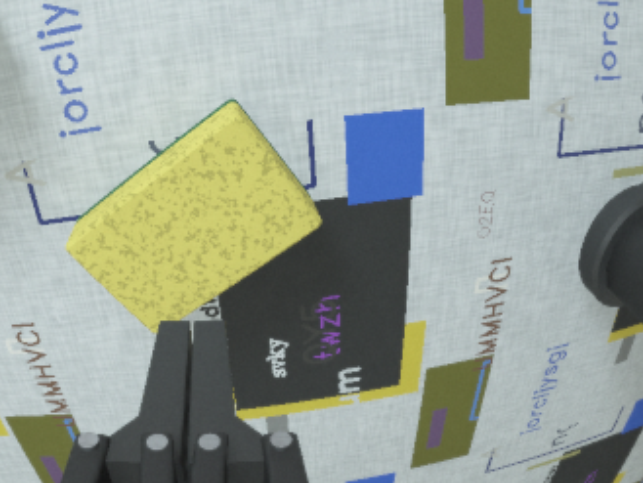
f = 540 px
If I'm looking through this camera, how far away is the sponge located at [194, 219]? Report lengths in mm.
244
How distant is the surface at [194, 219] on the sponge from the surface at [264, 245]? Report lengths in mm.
37
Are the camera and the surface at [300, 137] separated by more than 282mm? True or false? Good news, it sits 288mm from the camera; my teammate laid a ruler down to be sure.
true
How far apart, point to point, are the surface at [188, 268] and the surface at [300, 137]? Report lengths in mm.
93
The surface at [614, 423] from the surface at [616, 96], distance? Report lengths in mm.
368
